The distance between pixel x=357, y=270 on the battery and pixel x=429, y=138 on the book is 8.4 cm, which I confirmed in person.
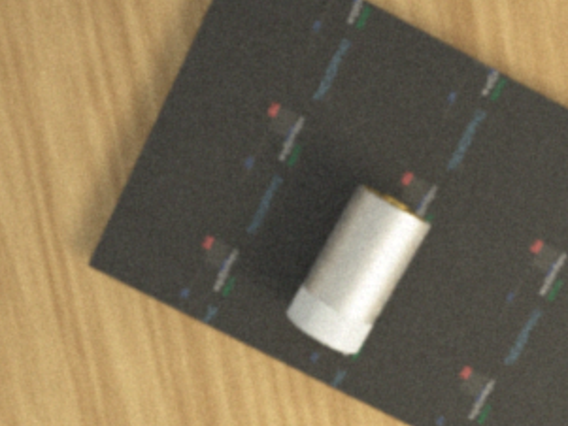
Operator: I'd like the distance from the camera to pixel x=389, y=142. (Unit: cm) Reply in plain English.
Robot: 51.1 cm from the camera.
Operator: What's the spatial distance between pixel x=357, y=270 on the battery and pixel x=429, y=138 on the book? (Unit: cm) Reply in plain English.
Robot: I get 8.4 cm.
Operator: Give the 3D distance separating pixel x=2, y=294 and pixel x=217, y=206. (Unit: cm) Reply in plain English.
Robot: It comes to 13.2 cm.
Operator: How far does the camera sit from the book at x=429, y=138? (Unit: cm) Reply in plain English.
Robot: Depth: 50.9 cm.
